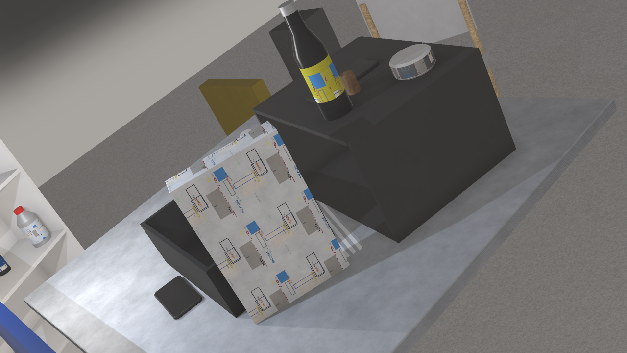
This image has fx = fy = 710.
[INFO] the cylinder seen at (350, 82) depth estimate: 139cm.
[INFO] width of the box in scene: 21cm.
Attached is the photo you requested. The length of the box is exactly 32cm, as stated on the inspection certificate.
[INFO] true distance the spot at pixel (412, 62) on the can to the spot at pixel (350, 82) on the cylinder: 14cm.
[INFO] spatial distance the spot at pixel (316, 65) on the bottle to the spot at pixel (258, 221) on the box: 30cm.
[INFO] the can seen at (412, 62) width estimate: 8cm.
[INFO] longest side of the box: 32cm.
